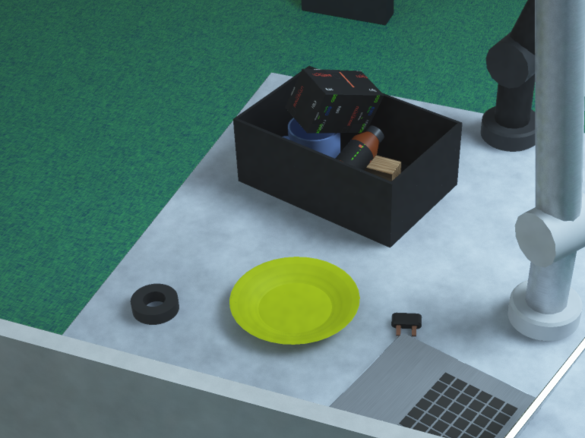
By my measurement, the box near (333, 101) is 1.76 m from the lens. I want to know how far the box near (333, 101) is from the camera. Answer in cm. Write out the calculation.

Distance ≈ 176.0 cm (given)
So the depth is 176.0 cm.
